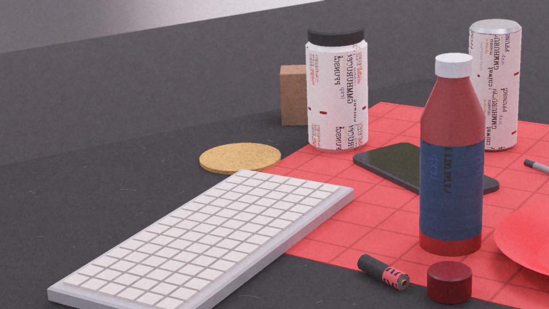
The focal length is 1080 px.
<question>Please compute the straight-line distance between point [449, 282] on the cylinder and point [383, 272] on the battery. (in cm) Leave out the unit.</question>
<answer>6.2</answer>
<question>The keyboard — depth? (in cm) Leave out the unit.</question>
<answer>92.6</answer>
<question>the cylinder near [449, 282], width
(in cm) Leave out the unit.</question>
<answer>3.4</answer>
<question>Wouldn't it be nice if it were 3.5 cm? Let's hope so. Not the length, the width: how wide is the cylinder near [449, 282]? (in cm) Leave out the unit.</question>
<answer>3.4</answer>
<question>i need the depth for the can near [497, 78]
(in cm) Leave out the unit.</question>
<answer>111.8</answer>
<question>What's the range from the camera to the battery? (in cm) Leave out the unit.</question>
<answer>87.9</answer>
